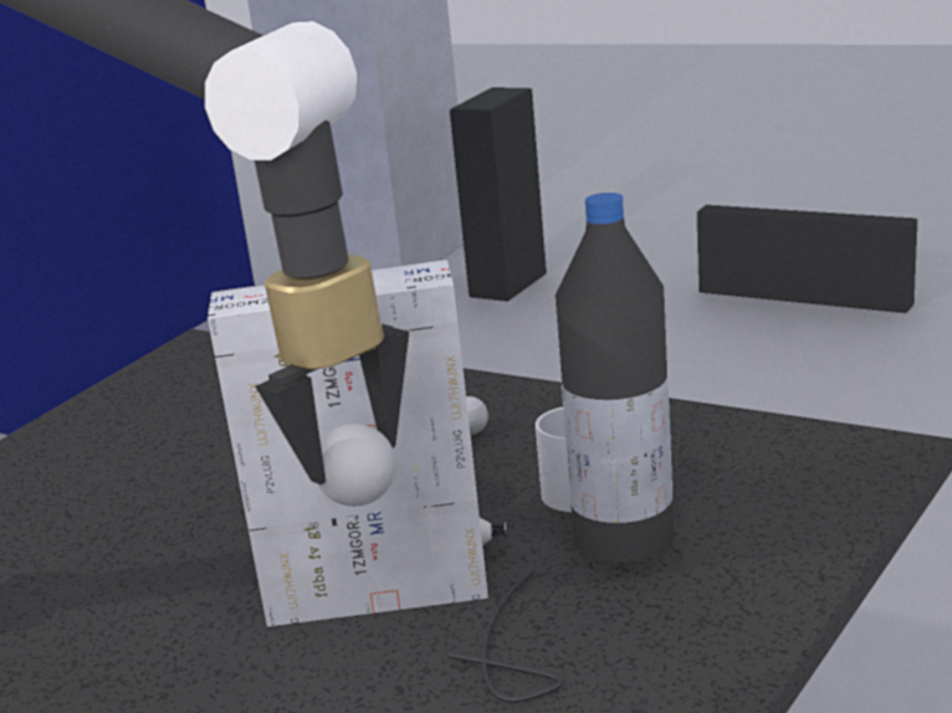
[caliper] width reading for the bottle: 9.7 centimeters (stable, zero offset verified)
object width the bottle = 9.7 centimeters.
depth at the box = 141 centimeters.
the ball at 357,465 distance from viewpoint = 114.3 centimeters.
